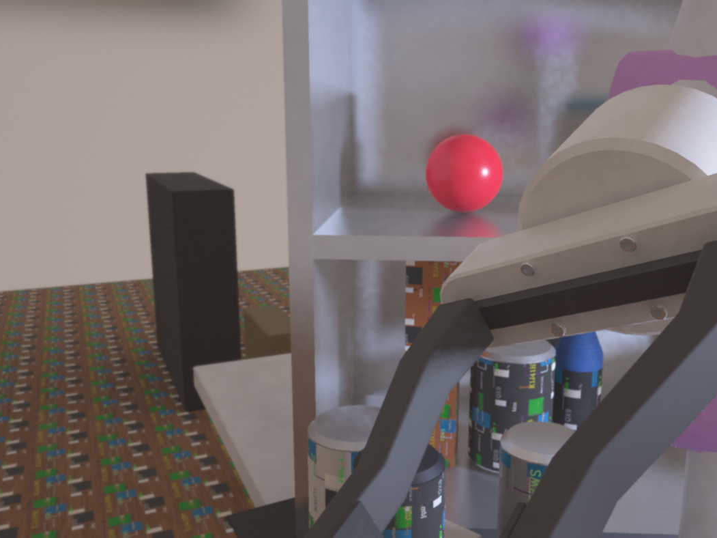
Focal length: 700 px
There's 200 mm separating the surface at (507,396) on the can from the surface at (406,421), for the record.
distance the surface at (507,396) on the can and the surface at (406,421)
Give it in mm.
200

